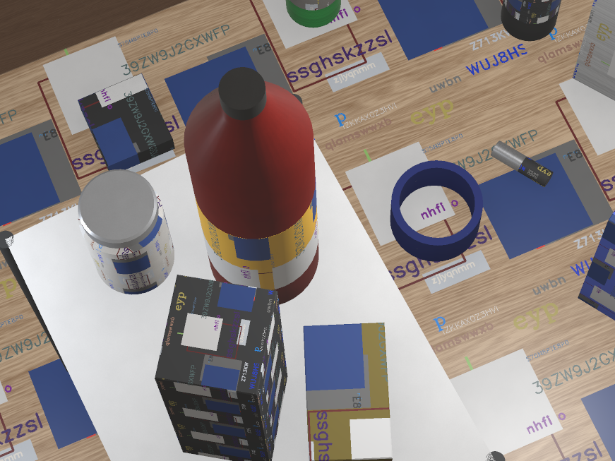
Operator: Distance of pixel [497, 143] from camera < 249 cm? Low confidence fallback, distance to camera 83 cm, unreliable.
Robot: Yes.
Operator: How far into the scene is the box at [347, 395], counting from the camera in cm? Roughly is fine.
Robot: 132
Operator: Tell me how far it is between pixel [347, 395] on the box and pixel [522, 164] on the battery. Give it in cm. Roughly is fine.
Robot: 54
